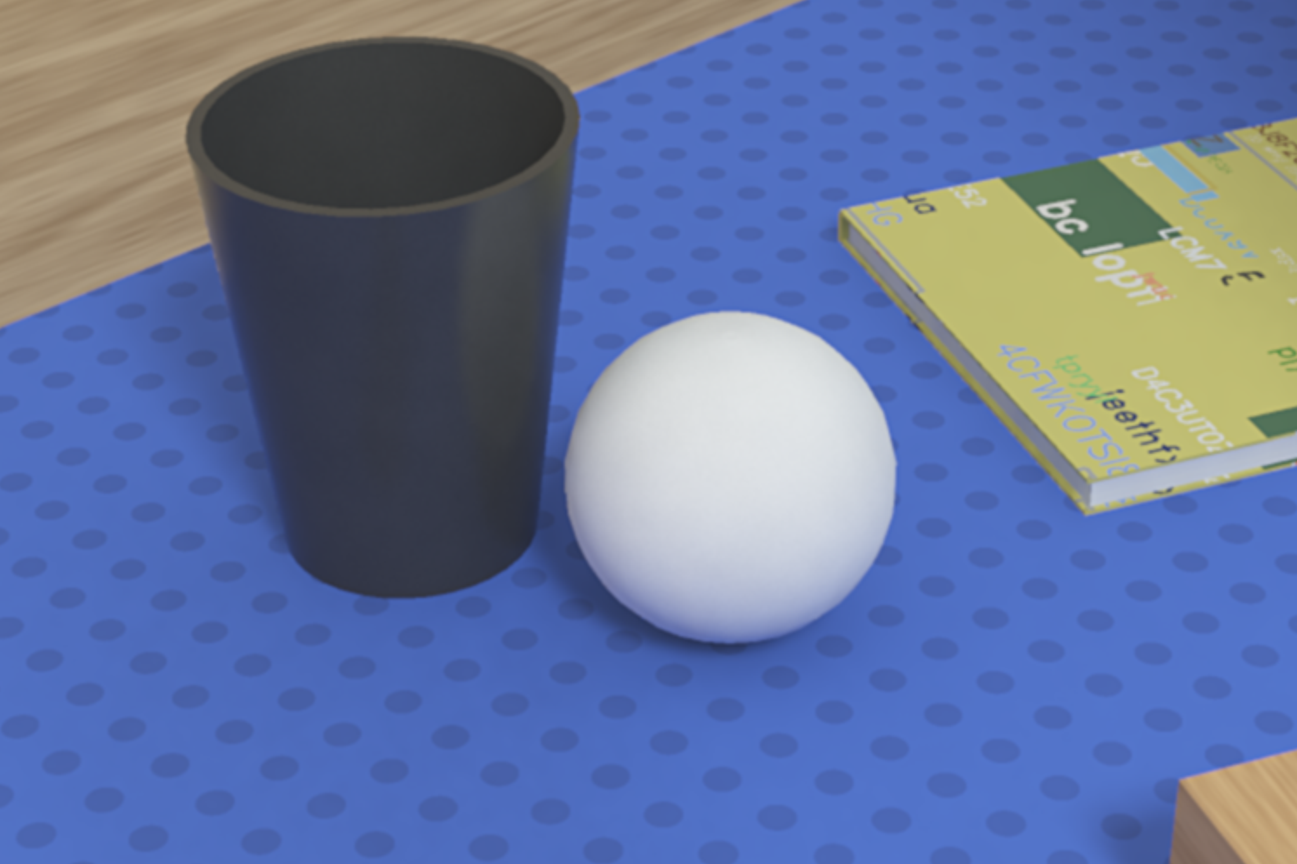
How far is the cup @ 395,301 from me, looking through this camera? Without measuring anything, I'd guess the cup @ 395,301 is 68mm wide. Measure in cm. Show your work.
Real size ~ 6.8 cm
Endpoints: (239, 355), (562, 274)
Size in the image = sqrt((562 - 239)**2 + (355 - 274)**2) = 333 px
Focal length ~ 2920 px
Depth = focal length * real size / size in the image = 2920 * 6.8 / 333 = 59.6 cm
